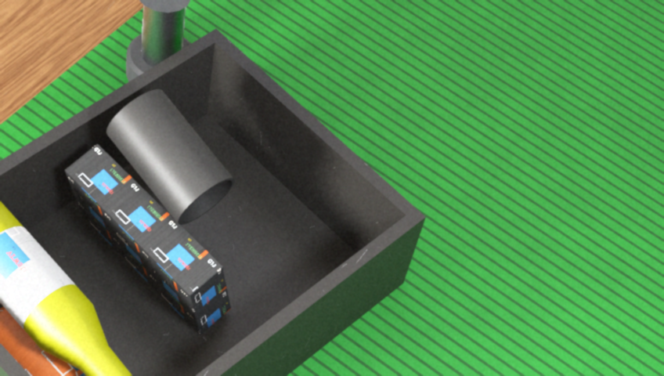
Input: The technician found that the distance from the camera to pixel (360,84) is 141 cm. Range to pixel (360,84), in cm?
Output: 141 cm
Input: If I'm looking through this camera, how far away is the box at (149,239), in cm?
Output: about 117 cm
